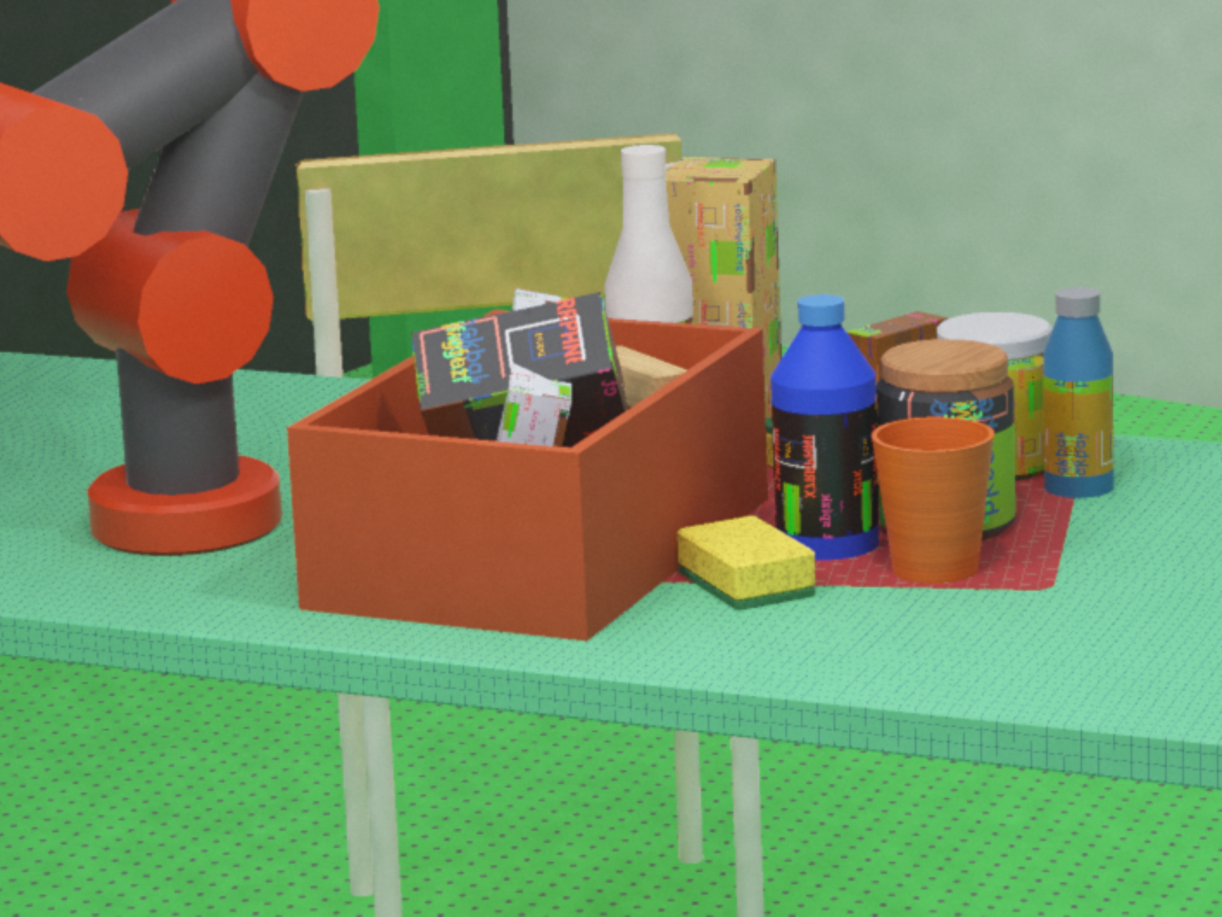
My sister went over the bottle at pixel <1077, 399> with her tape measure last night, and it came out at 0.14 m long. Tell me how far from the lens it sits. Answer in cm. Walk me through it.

Actual size ≈ 14.0 cm (as stated)
Edges: (1077, 287), (1077, 496)
Size in the image = 496 - 287 = 209 px
Focal length ≈ 3760 px
Distance = focal length * actual size / size in the image = 3760 * 14.0 / 209 = 251.9 cm
